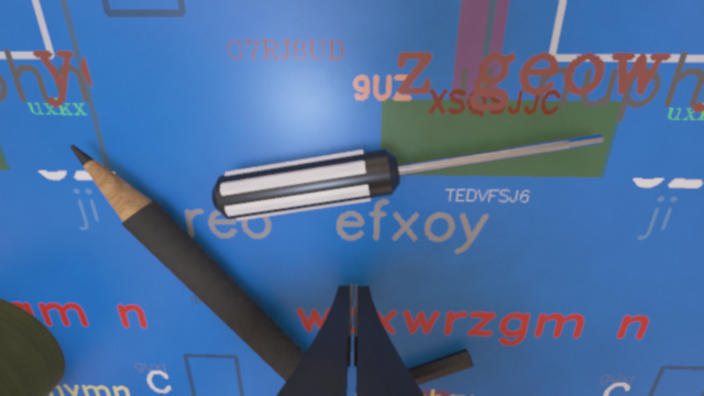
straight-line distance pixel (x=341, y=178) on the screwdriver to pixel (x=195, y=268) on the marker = 6 centimetres
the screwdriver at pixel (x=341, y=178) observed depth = 10 centimetres
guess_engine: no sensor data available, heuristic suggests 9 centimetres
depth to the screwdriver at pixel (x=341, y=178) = 10 centimetres
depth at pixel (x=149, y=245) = 11 centimetres
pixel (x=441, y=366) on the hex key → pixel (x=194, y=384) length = 11 centimetres
